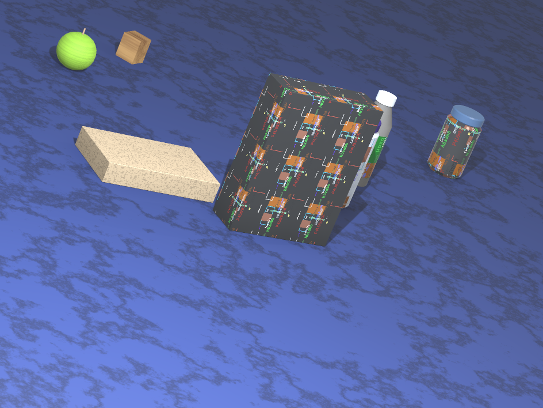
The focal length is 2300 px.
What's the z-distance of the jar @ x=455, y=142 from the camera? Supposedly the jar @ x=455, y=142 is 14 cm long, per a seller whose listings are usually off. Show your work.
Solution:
Physical size ≈ 11.8 cm
Opposite edges: (441, 174), (471, 108)
Size in pixels = √((471 − 441)² + (174 − 108)²) = 72 px
Depth = focal length × physical size ÷ size in pixels = 2300 × 11.8 ÷ 72 = 376.9 cm
